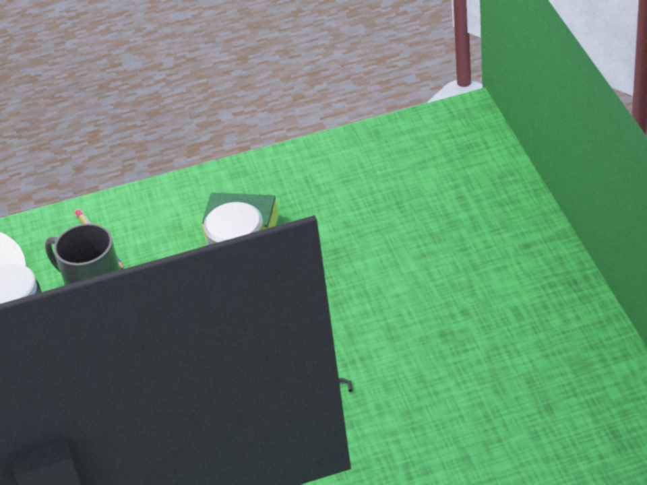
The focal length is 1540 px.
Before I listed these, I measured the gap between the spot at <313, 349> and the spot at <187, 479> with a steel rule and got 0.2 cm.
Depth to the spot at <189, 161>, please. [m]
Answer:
approx. 3.59 metres
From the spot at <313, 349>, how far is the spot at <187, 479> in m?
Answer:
About 0.2 metres, going by the photo. Is 0.2 cm a typo?
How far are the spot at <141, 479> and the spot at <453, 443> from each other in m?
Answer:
approx. 0.4 metres
